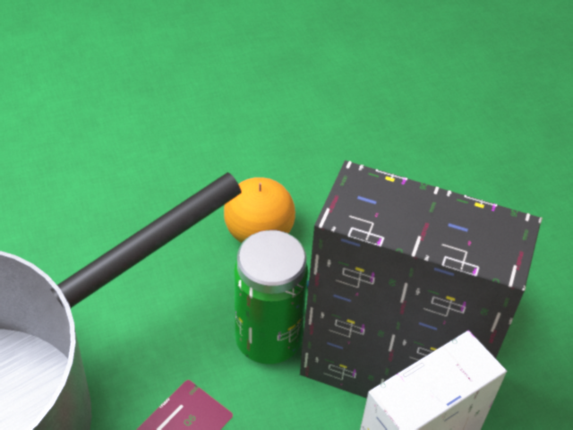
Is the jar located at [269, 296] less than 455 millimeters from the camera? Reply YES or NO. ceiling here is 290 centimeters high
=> NO
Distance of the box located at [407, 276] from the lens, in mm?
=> 605 millimeters
